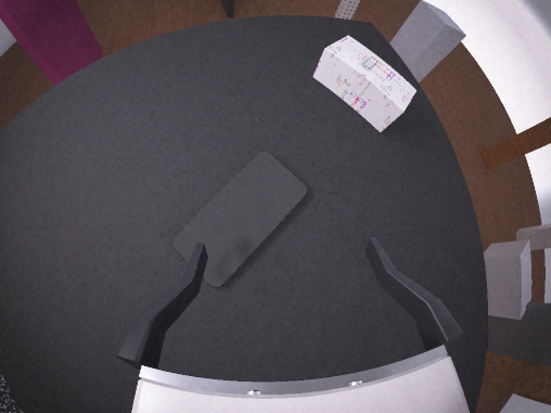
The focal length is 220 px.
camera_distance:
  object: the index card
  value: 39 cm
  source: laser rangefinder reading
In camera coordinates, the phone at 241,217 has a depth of 24 cm.
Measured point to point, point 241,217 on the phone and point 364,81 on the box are 24 cm apart.
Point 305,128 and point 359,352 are 31 cm apart.
